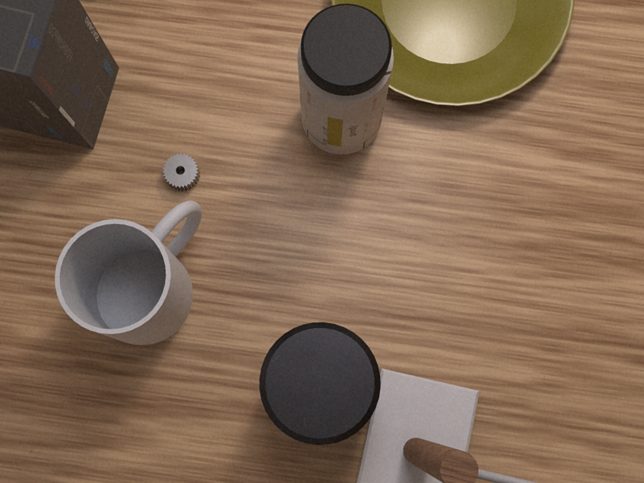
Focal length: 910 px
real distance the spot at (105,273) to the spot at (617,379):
38.1cm
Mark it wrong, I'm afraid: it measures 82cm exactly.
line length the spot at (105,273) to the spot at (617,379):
82cm
